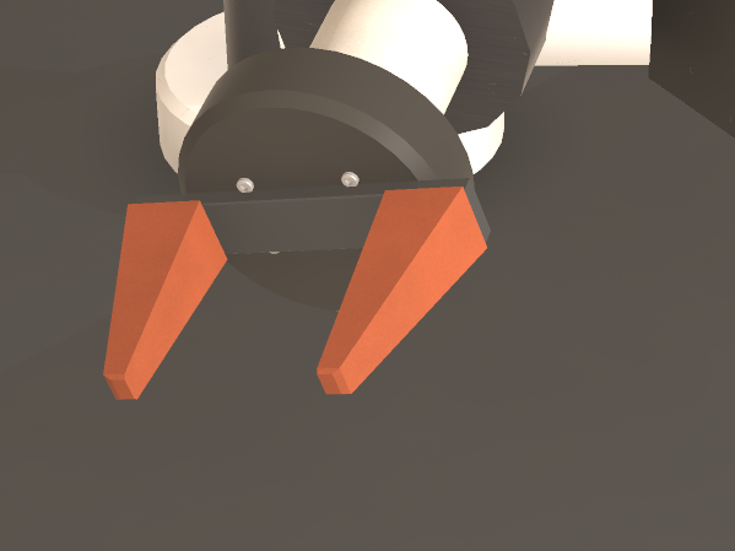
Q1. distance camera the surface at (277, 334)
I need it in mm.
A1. 1172 millimetres

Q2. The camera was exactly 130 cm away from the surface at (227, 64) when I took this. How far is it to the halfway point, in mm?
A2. 650 millimetres

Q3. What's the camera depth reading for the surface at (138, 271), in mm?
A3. 918 millimetres

